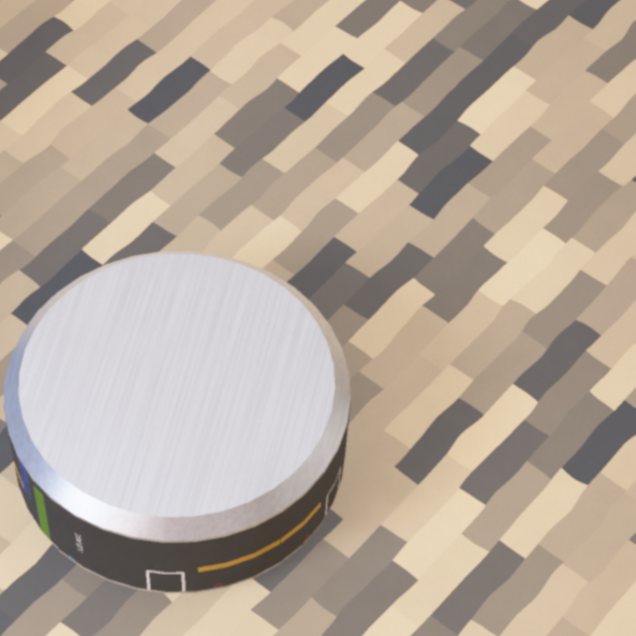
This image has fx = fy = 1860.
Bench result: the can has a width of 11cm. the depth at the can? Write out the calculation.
Real size = 11.0 cm (as stated)
Opposite edges: (6, 422), (348, 422)
Apparent size = 348 - 6 = 342 px
Distance = focal length * real size / apparent size = 1860 * 11.0 / 342 = 59.8 cm
